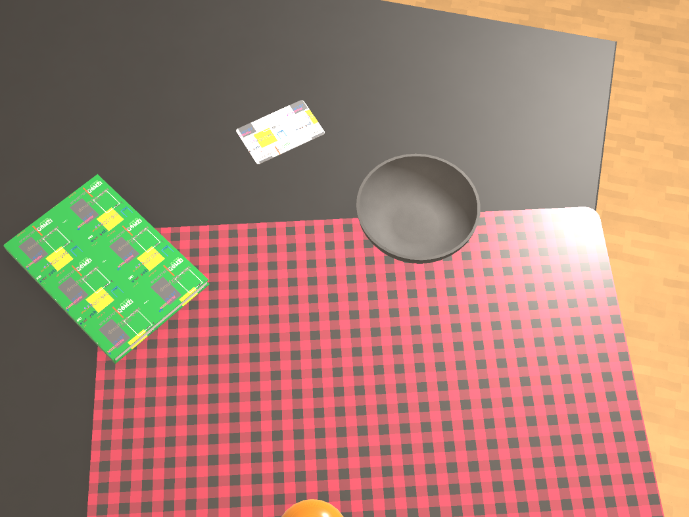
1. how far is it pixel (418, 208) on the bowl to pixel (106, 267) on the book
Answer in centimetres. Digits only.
33.1
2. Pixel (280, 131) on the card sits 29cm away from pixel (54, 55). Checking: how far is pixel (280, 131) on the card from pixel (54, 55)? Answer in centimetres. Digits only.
29
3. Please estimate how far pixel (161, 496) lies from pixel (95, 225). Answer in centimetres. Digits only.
29.6
